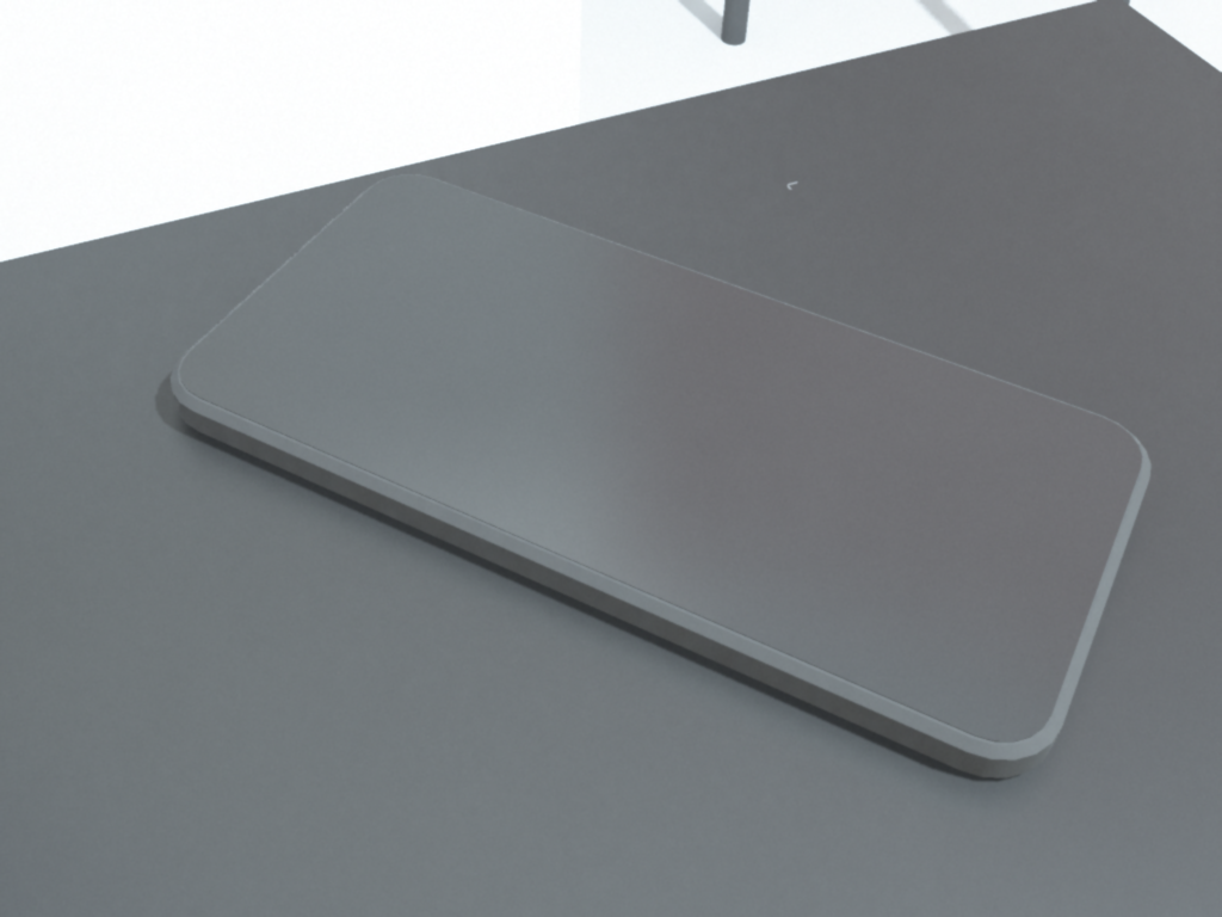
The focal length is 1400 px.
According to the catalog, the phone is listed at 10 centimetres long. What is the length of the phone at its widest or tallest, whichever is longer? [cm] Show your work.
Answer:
Physical size = 10.0 cm (from the question)
Answer: 10.0 cm
